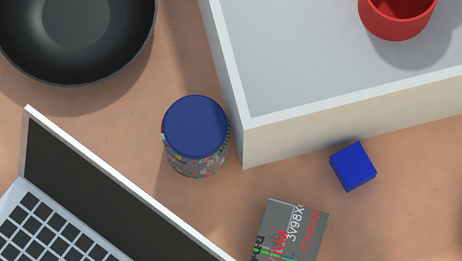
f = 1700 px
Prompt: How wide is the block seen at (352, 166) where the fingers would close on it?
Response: about 0.04 m

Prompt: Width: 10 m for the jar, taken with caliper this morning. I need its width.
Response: I think there's been a mix-up: it looks like 0.07 m, not 10 m.

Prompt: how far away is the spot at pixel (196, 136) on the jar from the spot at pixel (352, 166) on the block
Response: about 0.19 m

